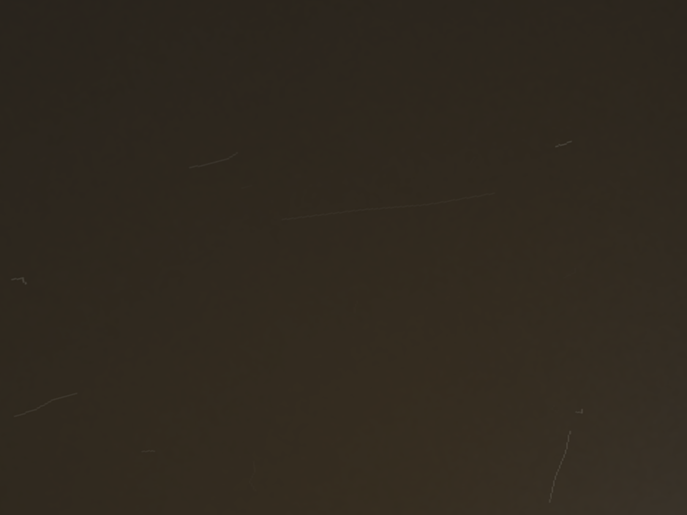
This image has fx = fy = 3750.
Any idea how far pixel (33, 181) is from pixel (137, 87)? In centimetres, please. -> 2.5cm
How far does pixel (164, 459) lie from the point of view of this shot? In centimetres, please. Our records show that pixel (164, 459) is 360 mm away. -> 36cm
